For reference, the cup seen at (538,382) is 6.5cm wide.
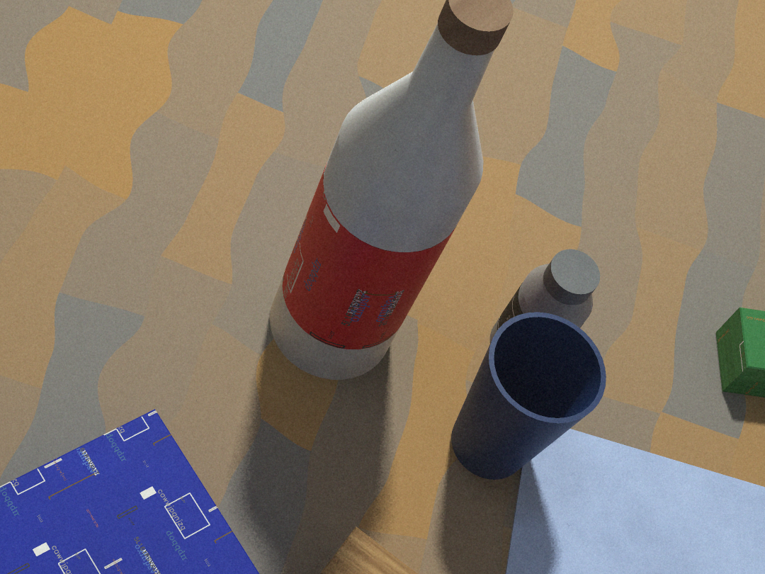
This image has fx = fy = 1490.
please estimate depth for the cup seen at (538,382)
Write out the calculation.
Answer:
Physical size = 6.5 cm (from the question)
Edge pixels: (486, 352), (556, 439)
Size in pixels = sqrt((556 - 486)^2 + (439 - 352)^2) = 112 px
Depth = focal length * physical size / size in pixels = 1490 * 6.5 / 112 = 86.5 cm
